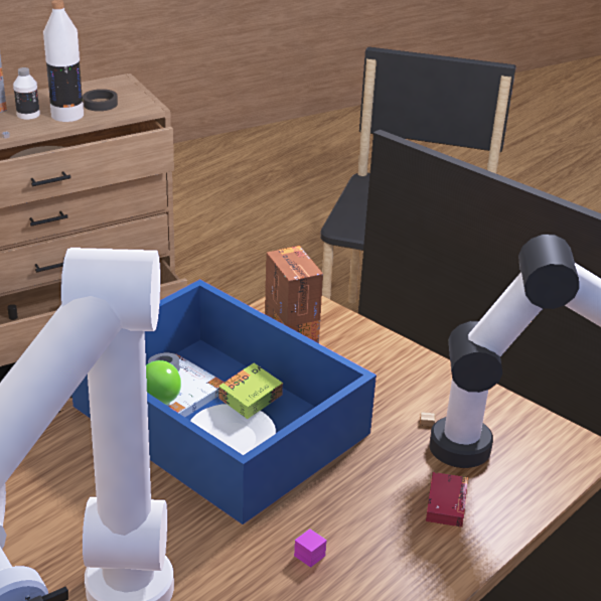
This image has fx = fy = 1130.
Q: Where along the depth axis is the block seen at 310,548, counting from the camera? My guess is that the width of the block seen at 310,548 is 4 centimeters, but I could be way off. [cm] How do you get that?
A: Physical size ≈ 4.8 cm
Edge pixels: (297, 538), (323, 557)
Size in the image = √((323 − 297)² + (557 − 538)²) = 32 px
Depth = focal length × physical size / size in the image = 1130 × 4.8 / 32 = 169.5 cm
